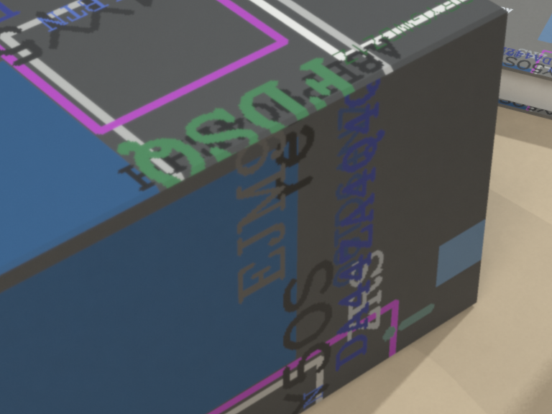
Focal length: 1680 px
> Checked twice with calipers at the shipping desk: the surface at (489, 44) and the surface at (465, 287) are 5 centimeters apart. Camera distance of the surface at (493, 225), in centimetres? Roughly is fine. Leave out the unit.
30
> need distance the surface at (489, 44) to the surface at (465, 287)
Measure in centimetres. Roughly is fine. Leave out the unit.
5
